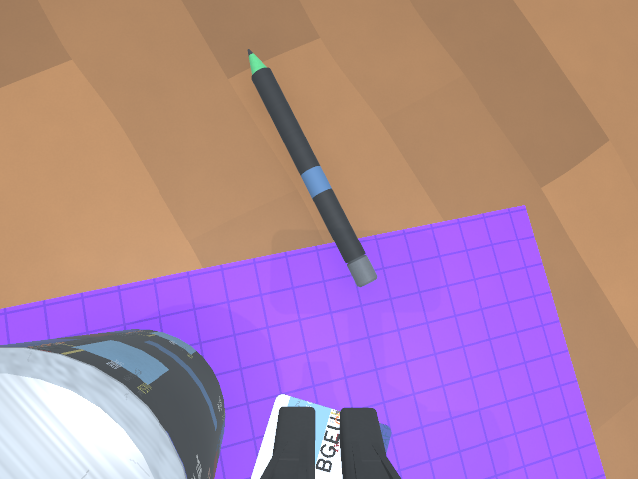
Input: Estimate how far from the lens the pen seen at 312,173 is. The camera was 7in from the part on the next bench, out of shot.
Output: About 7.7in.
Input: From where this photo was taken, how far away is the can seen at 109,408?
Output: About 3in.
